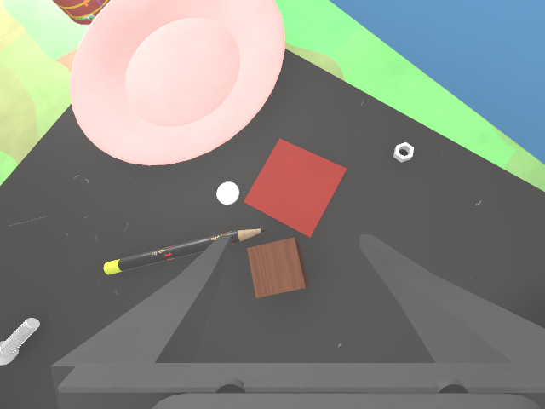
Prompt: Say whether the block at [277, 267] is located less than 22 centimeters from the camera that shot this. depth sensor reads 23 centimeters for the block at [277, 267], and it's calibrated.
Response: no

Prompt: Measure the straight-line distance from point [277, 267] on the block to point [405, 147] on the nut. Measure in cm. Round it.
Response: 16 centimeters

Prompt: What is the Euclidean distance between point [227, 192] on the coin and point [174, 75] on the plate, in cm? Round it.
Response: 16 centimeters

